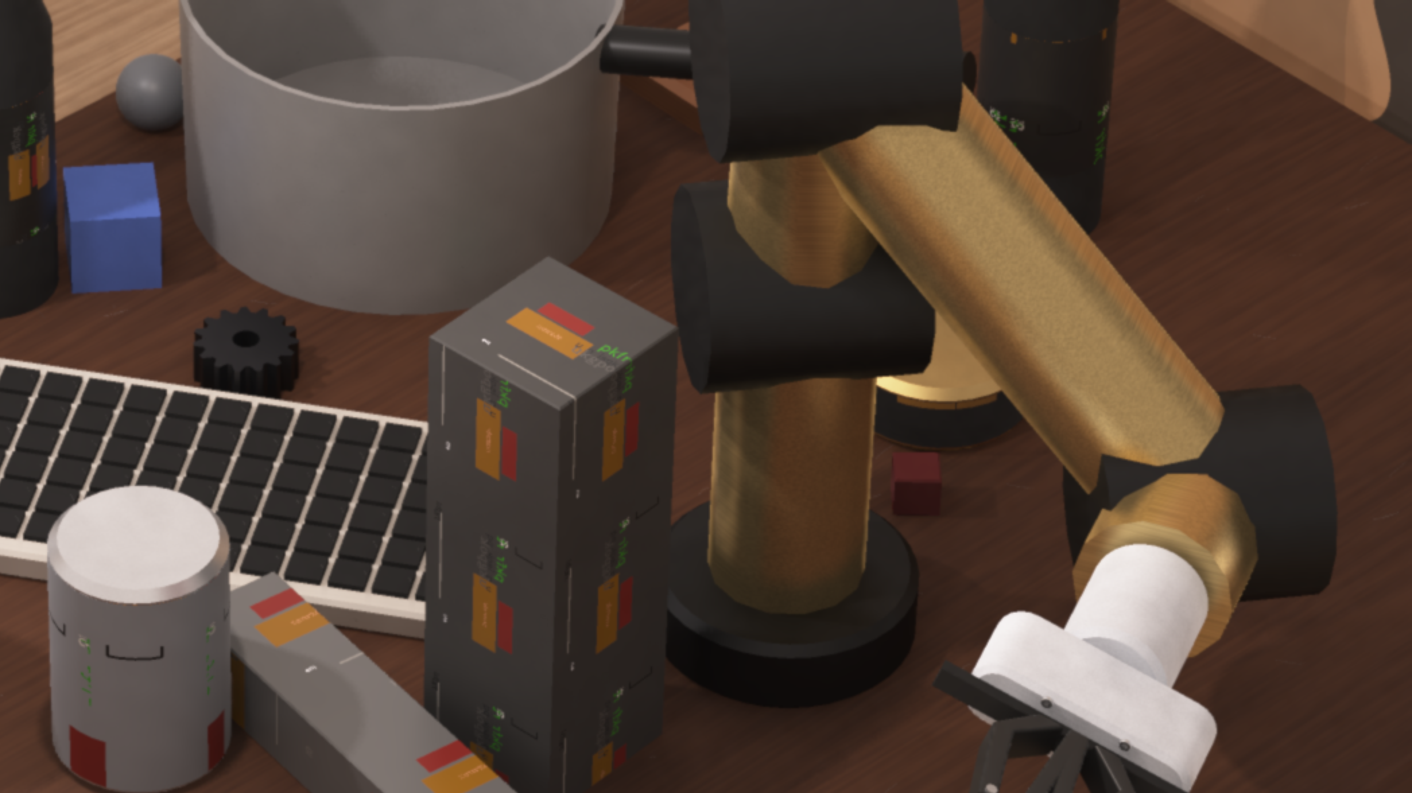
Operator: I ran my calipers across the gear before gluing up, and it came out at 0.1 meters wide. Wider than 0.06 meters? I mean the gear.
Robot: yes
